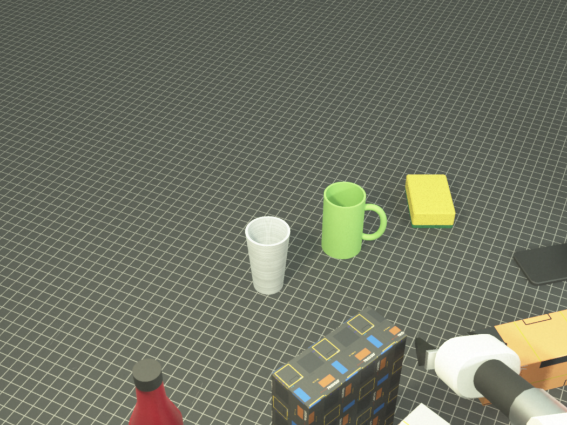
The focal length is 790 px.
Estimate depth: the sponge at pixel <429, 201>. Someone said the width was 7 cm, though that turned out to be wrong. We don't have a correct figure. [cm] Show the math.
Physical size ≈ 7.5 cm
Edges: (407, 201), (452, 201)
Size in pixels = 452 - 407 = 45 px
Depth = focal length × physical size / size in pixels = 790 × 7.5 / 45 = 131.7 cm
